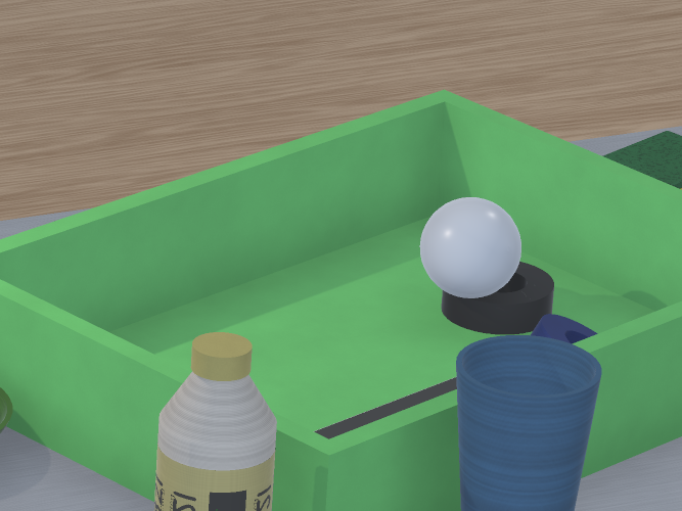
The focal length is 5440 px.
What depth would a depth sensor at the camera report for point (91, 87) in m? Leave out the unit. 5.16
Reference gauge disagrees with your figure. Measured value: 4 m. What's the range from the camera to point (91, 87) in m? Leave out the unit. 4
